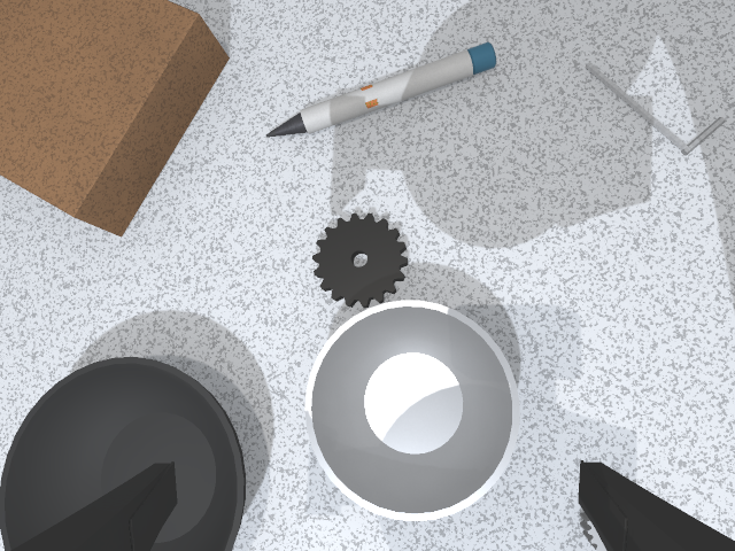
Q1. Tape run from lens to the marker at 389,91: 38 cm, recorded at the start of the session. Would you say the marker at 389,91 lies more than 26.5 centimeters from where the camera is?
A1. yes

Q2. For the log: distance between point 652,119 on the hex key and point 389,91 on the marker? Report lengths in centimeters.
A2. 18.7

